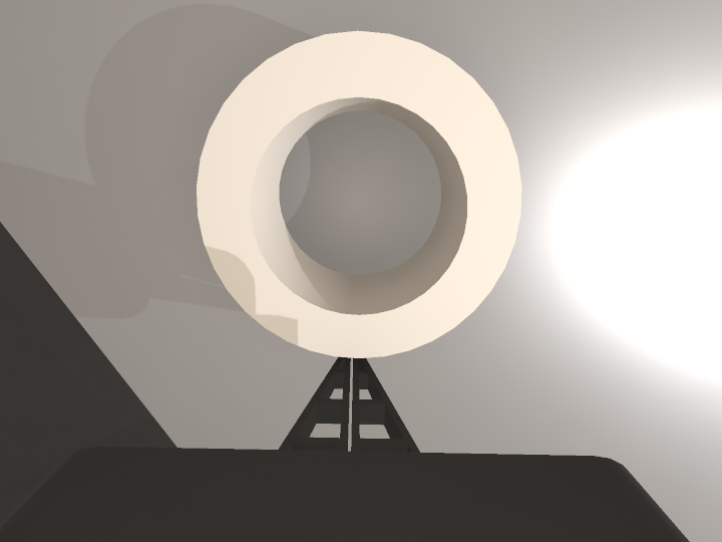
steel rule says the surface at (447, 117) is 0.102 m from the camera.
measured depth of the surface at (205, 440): 0.181 m
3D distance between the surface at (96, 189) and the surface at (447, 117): 0.131 m
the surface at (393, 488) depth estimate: 0.056 m
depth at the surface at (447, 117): 0.102 m
